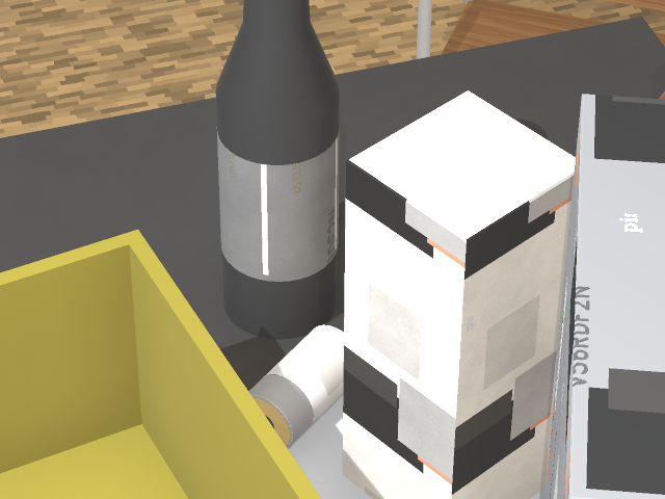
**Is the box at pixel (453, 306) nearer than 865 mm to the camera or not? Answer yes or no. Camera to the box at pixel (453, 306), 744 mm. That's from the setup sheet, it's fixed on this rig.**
Yes

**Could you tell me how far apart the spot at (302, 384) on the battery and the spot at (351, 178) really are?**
~128 mm

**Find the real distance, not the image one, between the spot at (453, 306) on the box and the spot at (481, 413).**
~58 mm

